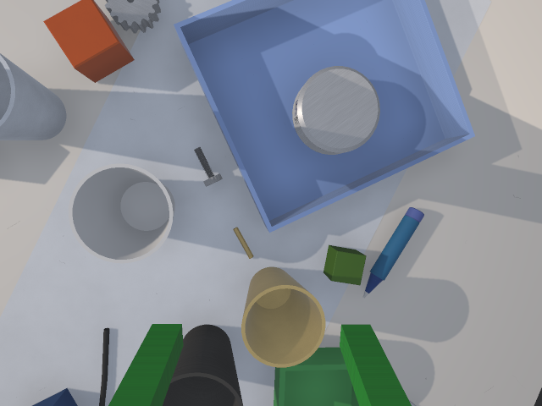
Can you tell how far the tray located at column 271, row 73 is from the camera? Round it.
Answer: The distance from the camera to the tray located at column 271, row 73 is 35 cm.
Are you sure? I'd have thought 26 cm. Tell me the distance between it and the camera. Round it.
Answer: The depth of the tray located at column 271, row 73 is 35 cm.
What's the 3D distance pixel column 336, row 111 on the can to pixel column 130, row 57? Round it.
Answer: The distance from pixel column 336, row 111 on the can to pixel column 130, row 57 is 21 cm.
